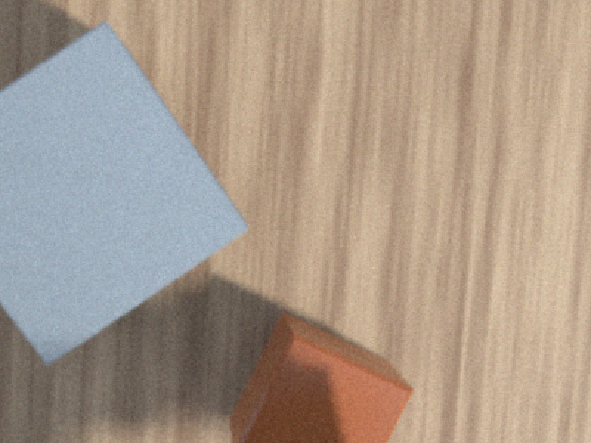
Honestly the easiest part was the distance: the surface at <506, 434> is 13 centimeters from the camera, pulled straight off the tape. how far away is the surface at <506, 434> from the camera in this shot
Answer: 13 centimeters.
